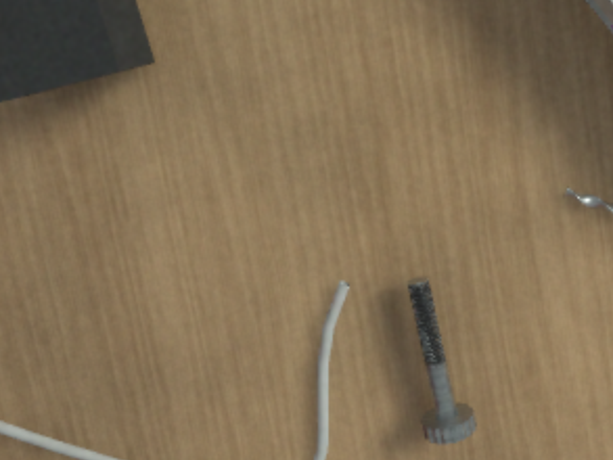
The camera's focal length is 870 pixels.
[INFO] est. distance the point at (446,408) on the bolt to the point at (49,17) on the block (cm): 13.6
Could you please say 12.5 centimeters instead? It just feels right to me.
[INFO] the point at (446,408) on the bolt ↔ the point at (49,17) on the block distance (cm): 13.6
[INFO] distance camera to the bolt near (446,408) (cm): 23
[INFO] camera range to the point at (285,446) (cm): 24.8
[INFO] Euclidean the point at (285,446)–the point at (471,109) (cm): 10.5
